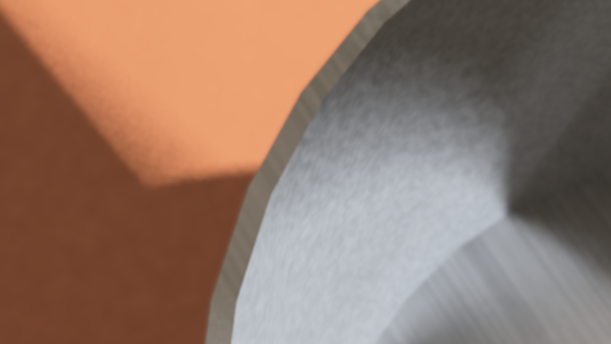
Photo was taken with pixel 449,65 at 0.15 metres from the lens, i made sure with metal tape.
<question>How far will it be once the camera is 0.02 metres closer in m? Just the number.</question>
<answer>0.13</answer>
